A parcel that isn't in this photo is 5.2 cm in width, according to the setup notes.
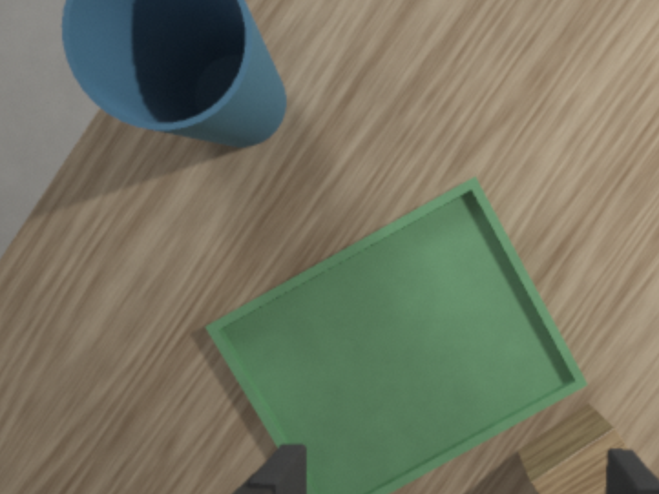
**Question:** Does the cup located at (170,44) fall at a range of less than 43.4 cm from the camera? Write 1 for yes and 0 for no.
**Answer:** 1

